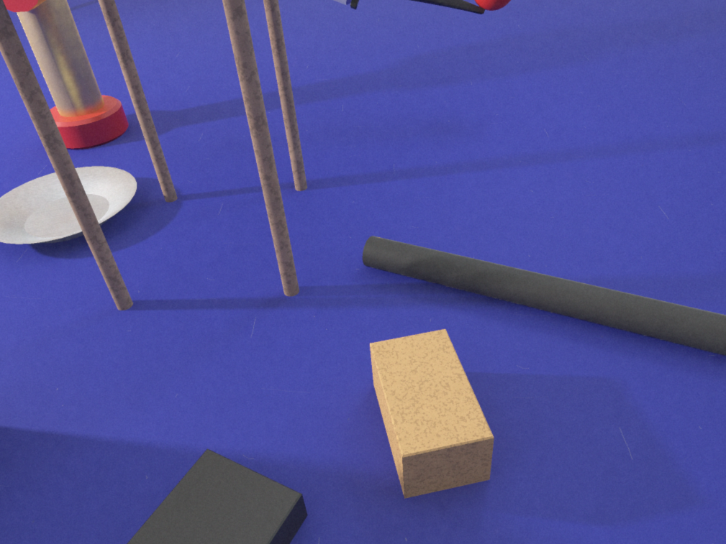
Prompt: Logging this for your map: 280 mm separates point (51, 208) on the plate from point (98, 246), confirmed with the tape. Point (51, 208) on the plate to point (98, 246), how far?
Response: 280 mm

